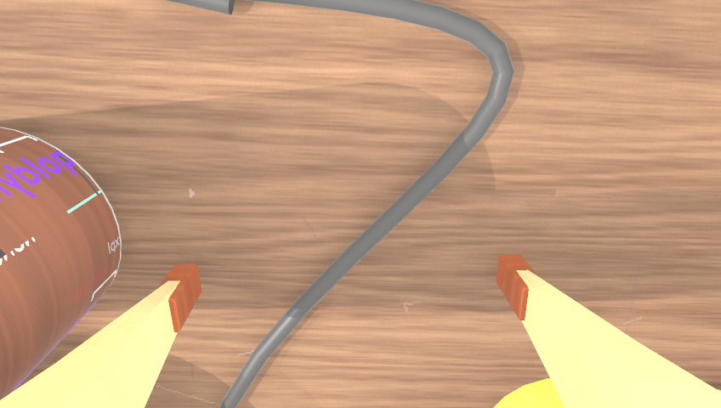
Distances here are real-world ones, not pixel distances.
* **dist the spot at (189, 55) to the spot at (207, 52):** 0.005 m.
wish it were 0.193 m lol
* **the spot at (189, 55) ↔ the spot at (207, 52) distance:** 0.005 m.
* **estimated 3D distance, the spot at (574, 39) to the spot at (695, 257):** 0.087 m.
